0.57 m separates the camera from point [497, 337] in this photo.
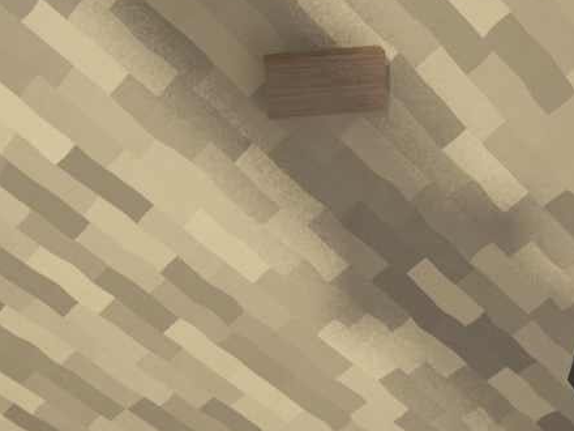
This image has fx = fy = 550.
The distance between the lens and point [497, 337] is 0.57 m.
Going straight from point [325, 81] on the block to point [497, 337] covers 0.322 m.
